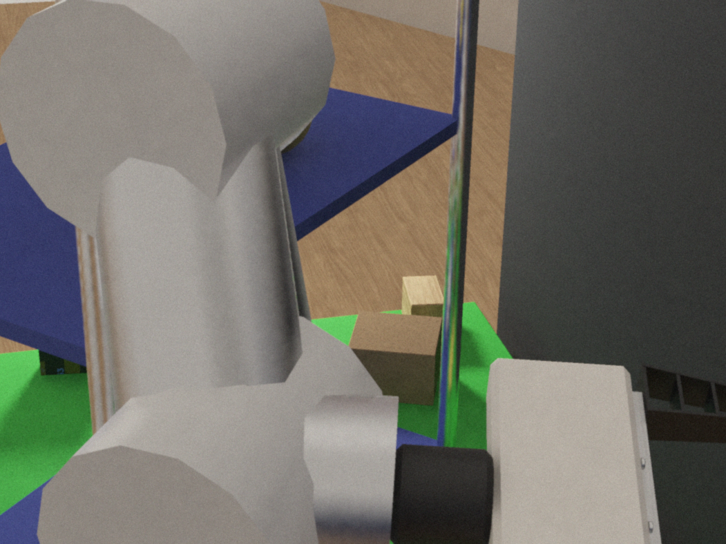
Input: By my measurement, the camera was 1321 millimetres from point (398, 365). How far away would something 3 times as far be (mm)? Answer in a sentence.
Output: It works out to 3963 millimetres.
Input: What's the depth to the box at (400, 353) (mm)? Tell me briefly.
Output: 1315 millimetres.
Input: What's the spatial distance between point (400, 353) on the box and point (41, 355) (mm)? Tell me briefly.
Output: 346 millimetres
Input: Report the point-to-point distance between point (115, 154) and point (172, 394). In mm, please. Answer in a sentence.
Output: It comes to 104 millimetres.
